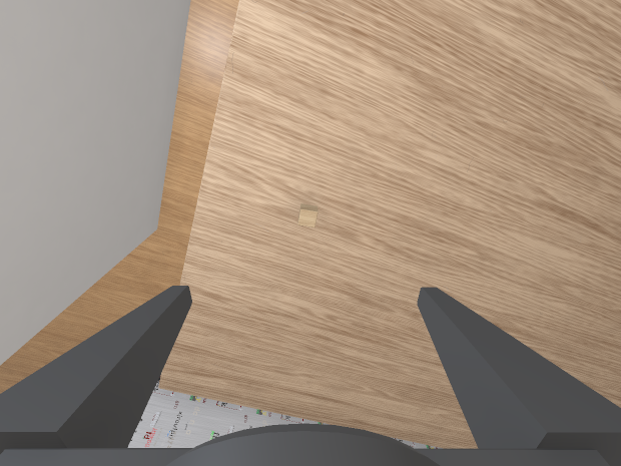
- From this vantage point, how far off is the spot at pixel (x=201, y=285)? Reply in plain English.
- Maybe 0.51 metres.
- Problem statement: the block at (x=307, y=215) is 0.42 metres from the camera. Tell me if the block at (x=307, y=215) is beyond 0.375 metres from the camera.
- yes
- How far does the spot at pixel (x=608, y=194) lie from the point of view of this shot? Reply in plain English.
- The depth is 0.444 metres.
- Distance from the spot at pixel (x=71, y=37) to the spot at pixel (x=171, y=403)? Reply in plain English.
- Straight line: 0.79 metres.
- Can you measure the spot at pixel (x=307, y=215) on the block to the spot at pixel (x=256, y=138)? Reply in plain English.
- It comes to 0.138 metres.
